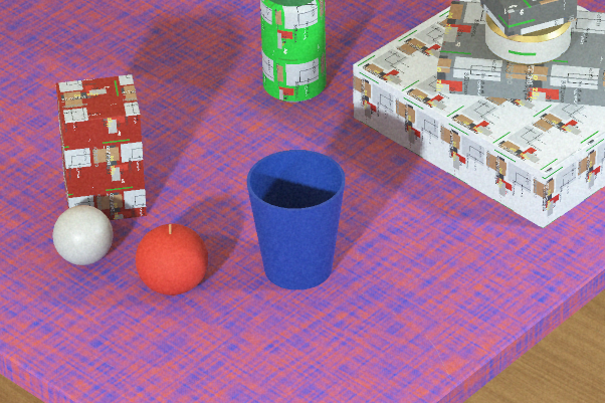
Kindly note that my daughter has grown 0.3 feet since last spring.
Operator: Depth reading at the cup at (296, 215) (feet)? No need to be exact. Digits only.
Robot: 9
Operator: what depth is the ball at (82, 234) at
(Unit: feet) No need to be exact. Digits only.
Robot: 9
